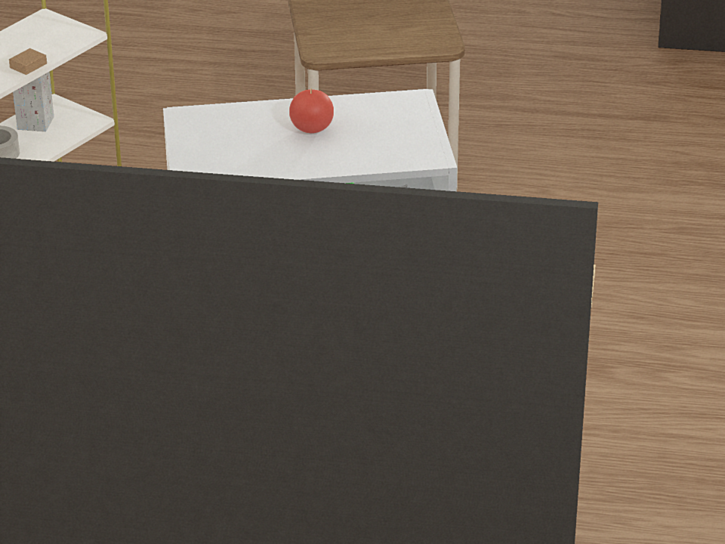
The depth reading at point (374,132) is 4 m.
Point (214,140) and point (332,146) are 0.2 m apart.
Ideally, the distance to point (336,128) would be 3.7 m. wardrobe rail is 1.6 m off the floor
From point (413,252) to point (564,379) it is 0.4 m.
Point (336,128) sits 4 m from the camera.
